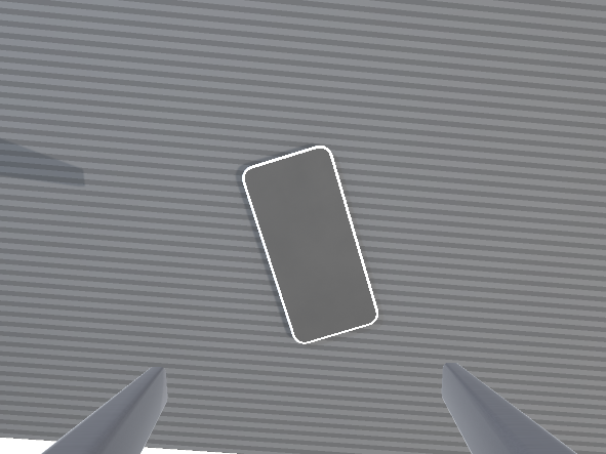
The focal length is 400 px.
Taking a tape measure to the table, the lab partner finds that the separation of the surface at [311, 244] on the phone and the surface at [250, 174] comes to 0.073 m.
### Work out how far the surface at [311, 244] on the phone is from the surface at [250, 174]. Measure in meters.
0.073 m

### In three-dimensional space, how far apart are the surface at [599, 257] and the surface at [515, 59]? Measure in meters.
0.178 m

